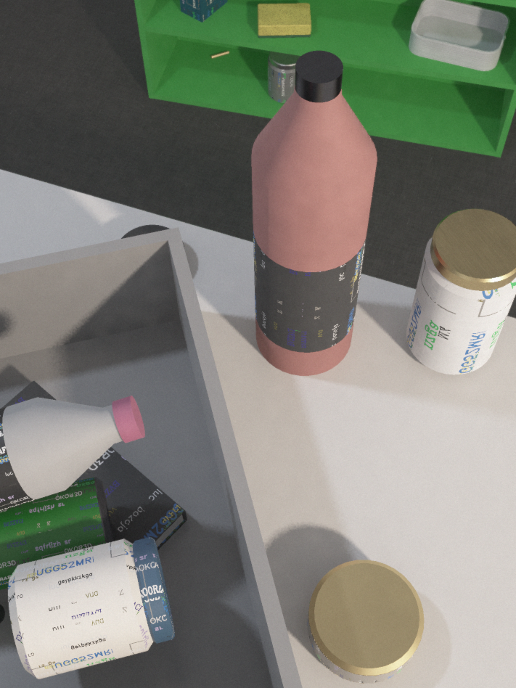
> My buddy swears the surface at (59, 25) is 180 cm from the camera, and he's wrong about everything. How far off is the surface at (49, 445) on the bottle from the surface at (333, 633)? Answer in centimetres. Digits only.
24.6
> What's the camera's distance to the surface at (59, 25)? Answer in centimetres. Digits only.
232.1
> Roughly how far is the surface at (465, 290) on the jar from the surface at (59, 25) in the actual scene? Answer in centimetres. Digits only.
191.4
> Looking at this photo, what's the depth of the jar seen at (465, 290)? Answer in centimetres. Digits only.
70.2
